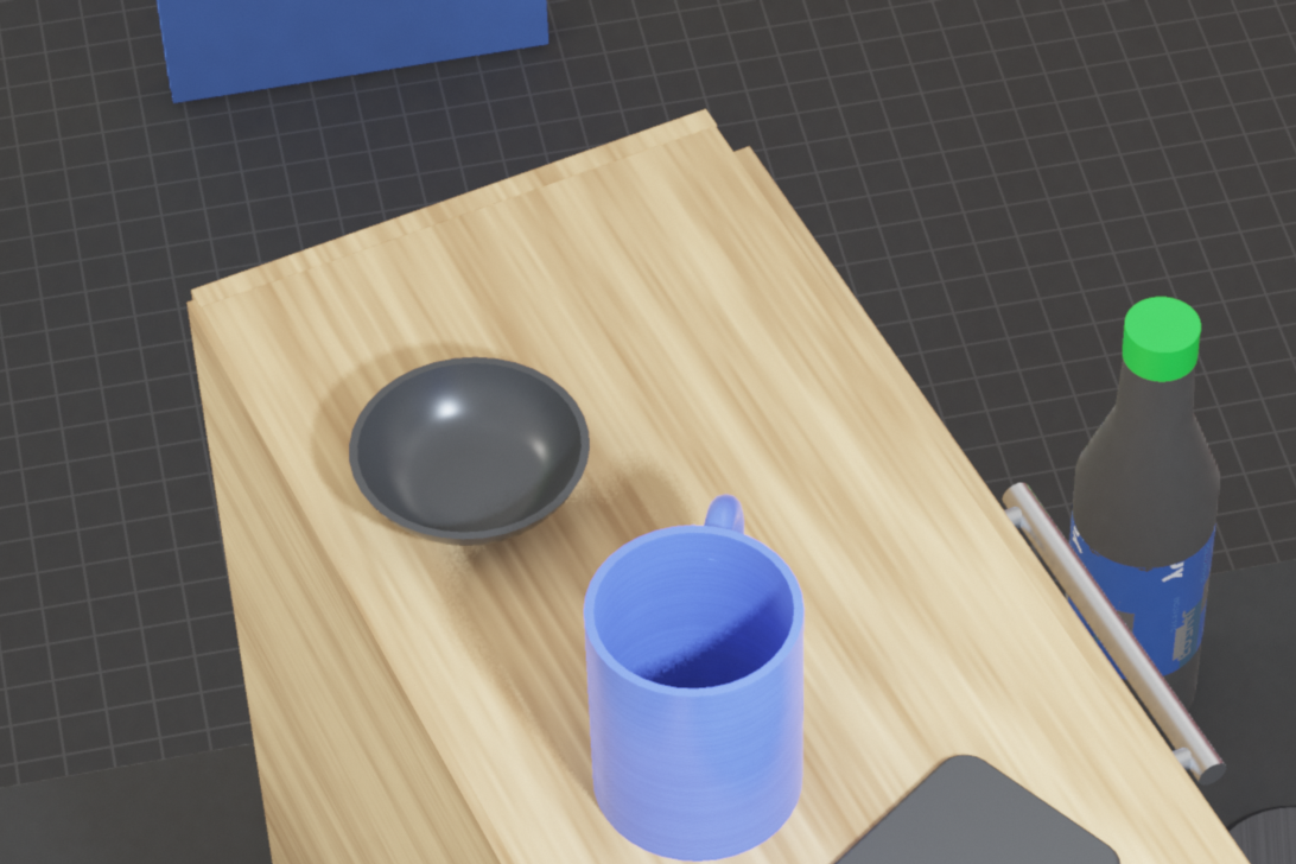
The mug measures 0.07 meters across.
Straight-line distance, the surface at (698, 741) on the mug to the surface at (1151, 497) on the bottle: 0.46 meters.
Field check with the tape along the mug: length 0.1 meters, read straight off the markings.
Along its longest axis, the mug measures 0.1 meters.
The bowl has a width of 0.08 meters.
